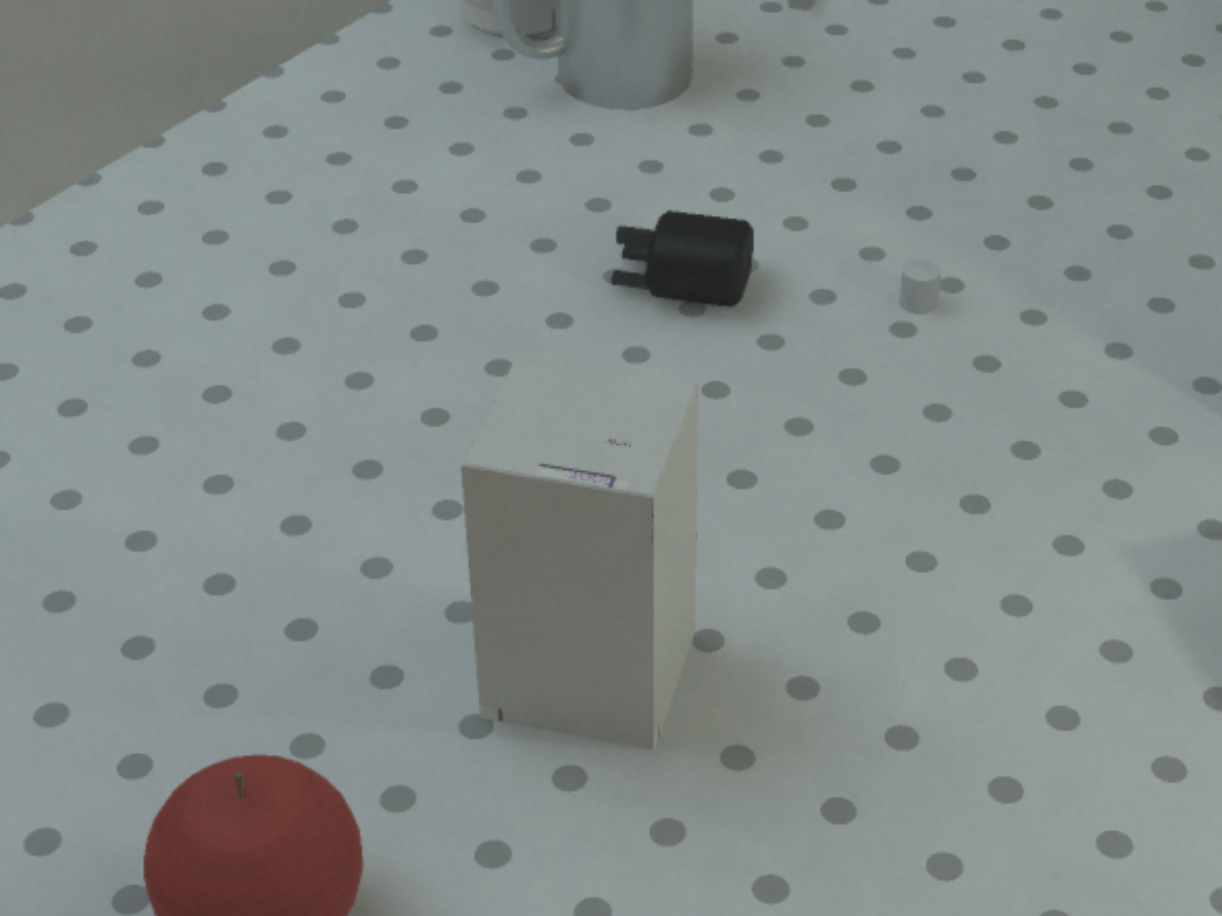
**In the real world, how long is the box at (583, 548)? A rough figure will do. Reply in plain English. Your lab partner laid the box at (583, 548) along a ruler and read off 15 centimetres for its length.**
From what you told me, 15 centimetres.

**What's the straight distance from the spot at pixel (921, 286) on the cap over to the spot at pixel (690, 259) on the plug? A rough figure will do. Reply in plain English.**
Straight line: 12 centimetres.

